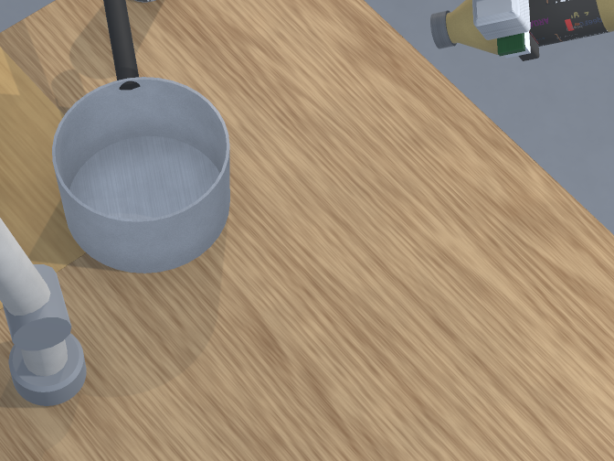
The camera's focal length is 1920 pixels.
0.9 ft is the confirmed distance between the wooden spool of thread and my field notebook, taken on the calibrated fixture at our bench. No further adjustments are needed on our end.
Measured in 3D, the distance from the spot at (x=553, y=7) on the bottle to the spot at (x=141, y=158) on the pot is 1.8 ft.
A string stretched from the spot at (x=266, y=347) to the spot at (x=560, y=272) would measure 1 ft.
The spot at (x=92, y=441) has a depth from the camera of 5.8 ft.
